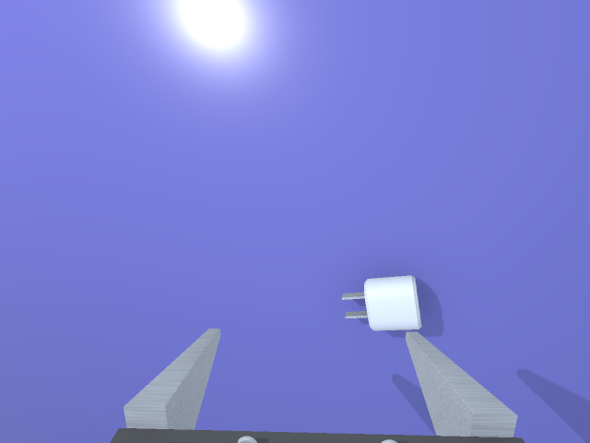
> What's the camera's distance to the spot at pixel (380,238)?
The distance between the lens and the spot at pixel (380,238) is 0.215 m.
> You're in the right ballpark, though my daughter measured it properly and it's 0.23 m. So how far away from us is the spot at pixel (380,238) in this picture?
Measured from the camera, the spot at pixel (380,238) is 0.23 m away.
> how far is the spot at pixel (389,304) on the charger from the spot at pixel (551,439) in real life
The segment joining the spot at pixel (389,304) on the charger and the spot at pixel (551,439) has a length of 0.143 m.
